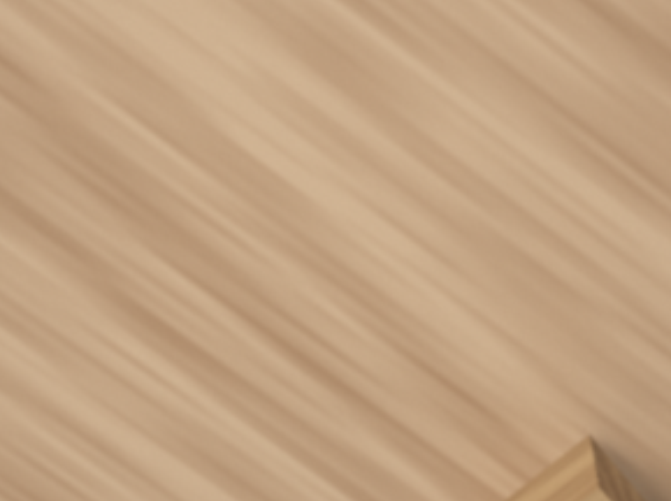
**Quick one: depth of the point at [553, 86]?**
0.126 m from the camera.

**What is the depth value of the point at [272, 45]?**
Depth: 0.139 m.

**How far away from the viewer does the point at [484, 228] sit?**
About 0.131 m from the camera.

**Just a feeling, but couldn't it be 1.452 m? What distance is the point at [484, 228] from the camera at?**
Roughly 0.131 m from the viewpoint.

